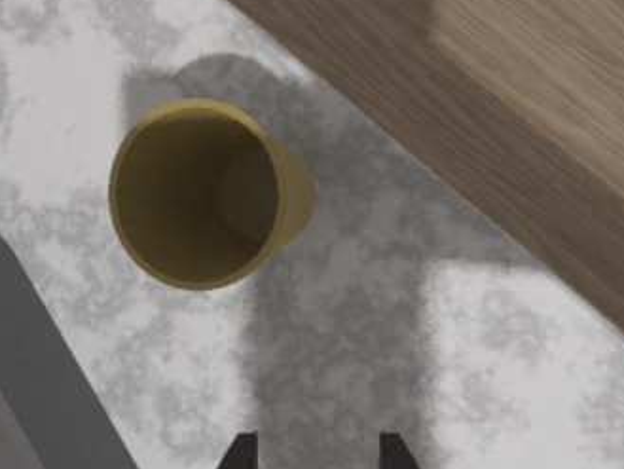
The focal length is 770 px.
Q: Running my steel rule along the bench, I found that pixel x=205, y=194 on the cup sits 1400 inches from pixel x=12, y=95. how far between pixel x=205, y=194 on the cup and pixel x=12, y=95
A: I think there's been a mix-up: it looks like 4.5 inches, not 1400 inches.
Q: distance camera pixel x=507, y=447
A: 12.5 inches
